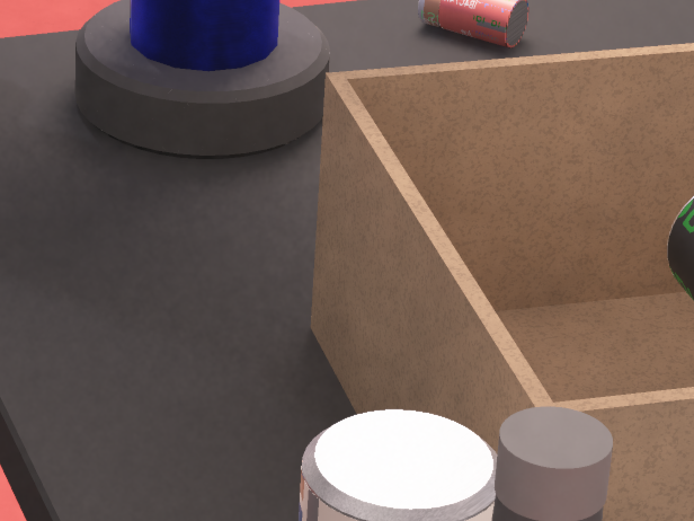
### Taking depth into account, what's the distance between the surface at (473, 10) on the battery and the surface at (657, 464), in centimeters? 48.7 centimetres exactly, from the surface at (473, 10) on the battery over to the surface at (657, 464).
48.7

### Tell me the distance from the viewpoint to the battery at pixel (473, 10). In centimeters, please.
142.4

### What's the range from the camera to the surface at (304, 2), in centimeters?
315.3

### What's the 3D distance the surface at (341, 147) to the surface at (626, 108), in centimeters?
12.2

